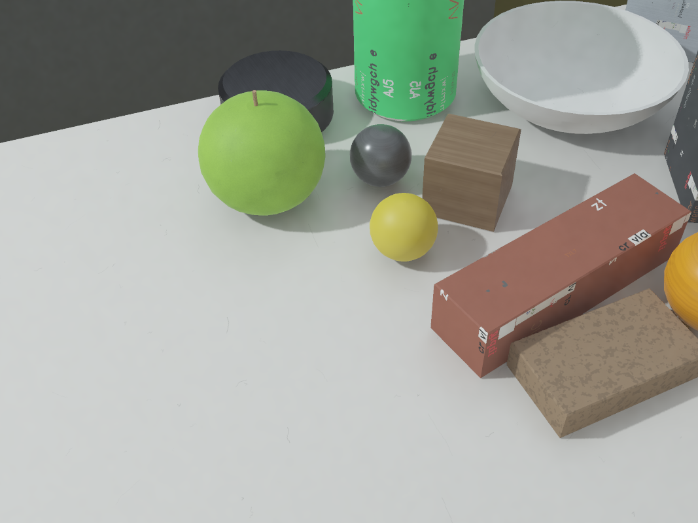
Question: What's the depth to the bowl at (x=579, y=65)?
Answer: 65.1 centimetres.

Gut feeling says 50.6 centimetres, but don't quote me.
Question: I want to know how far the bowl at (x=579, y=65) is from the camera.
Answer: 65.1 centimetres.

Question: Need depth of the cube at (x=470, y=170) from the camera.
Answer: 49.9 centimetres.

